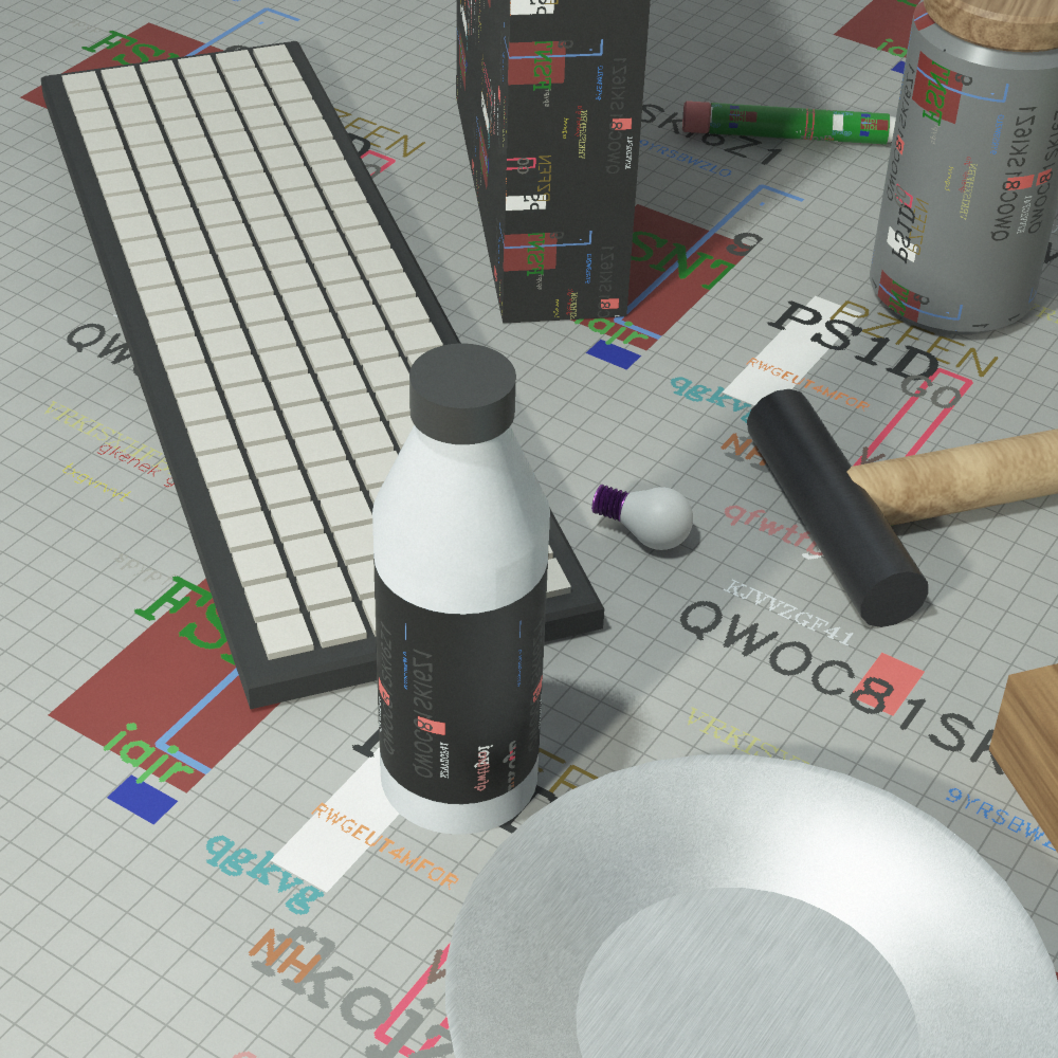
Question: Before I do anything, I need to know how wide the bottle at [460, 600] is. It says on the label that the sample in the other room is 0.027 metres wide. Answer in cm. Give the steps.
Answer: Distance from the camera ≈ 60.7 cm
Endpoints: (375, 588), (546, 588)
Apparent size = 546 - 375 = 171 px
Focal length ≈ 2020 px
Real size = distance from the camera × apparent size / focal length = 60.7 × 171 / 2020 = 5.1 cm
